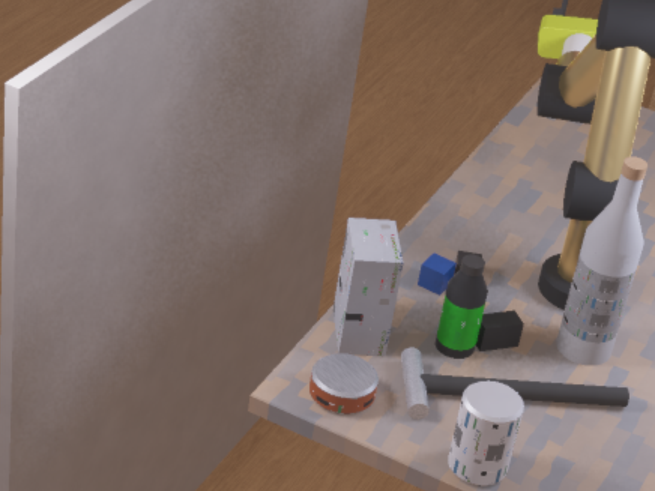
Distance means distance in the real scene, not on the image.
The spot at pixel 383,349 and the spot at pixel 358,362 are 0.07 m apart.
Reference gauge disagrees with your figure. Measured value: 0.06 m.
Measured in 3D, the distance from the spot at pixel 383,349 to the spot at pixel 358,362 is 0.06 m.
